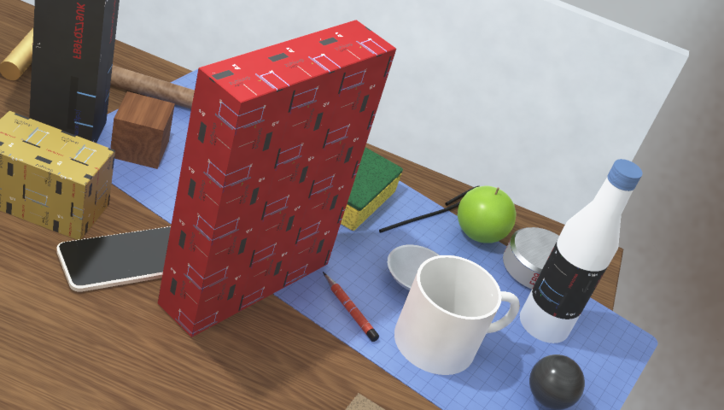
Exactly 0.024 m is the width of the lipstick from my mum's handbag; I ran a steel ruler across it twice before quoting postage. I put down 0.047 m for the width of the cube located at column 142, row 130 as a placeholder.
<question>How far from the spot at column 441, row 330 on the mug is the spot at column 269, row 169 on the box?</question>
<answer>0.246 m.</answer>
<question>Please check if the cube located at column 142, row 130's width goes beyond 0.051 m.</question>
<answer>Yes.</answer>
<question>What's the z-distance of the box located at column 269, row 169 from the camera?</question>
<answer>0.89 m.</answer>
